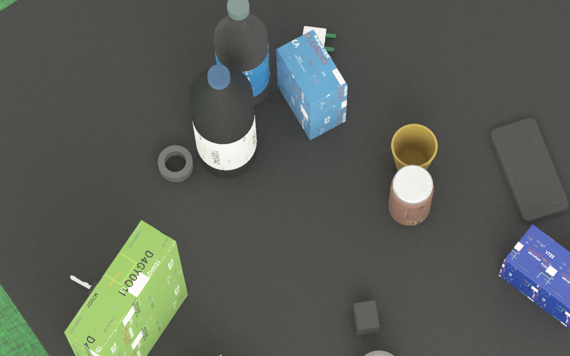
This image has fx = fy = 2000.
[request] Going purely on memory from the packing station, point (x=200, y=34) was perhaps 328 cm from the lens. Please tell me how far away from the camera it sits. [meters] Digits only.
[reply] 3.01
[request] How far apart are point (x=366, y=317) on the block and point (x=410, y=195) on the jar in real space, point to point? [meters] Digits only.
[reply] 0.19
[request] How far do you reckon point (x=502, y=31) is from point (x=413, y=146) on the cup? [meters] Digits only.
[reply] 0.23
